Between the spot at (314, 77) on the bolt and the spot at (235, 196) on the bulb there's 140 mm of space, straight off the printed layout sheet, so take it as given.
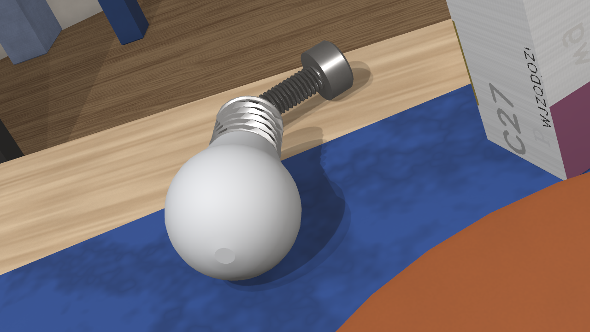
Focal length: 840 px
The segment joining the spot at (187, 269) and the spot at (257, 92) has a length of 151 mm.
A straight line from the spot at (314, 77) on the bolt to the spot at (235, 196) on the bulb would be 140 mm long.
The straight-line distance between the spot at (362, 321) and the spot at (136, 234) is 179 mm.
